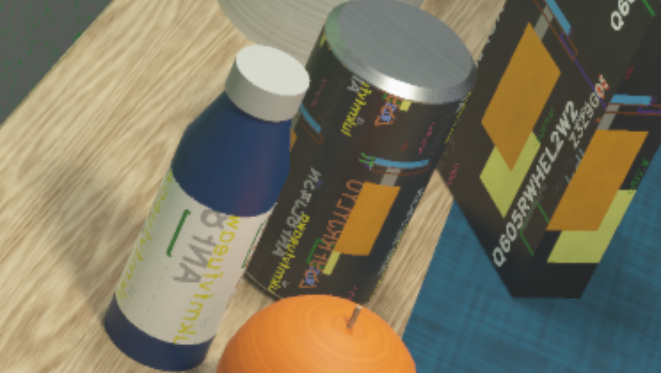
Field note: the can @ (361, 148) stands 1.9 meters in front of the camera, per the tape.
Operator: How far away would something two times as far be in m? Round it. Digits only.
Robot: 3.8
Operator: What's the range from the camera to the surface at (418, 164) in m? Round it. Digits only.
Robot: 1.9
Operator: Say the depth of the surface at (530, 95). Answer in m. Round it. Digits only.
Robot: 2
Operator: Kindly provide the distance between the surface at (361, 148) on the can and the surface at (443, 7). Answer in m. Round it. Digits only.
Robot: 0.3
